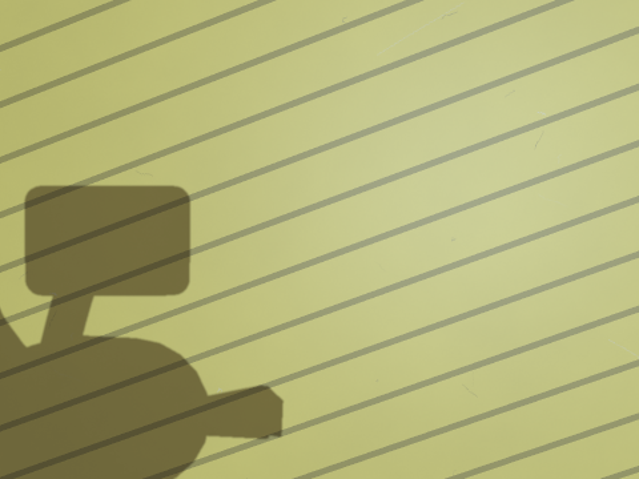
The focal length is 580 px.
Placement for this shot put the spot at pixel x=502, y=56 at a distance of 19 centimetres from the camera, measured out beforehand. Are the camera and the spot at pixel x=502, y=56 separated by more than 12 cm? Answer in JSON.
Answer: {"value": true}
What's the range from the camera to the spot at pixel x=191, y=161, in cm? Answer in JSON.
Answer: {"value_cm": 19}
